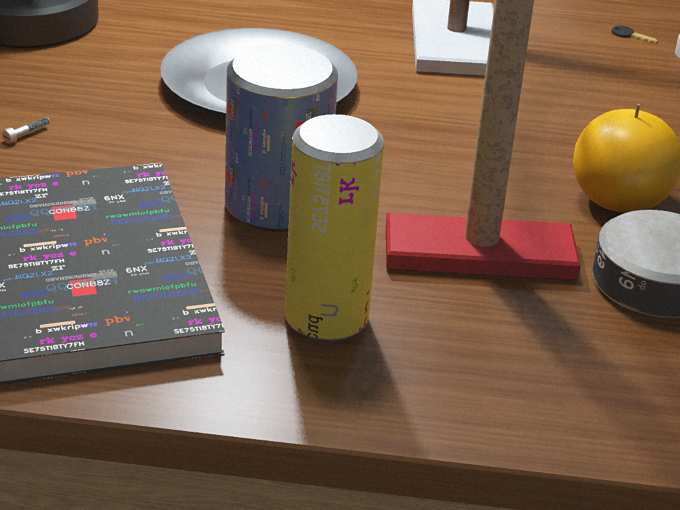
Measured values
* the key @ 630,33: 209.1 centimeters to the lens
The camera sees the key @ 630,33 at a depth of 209.1 centimeters.
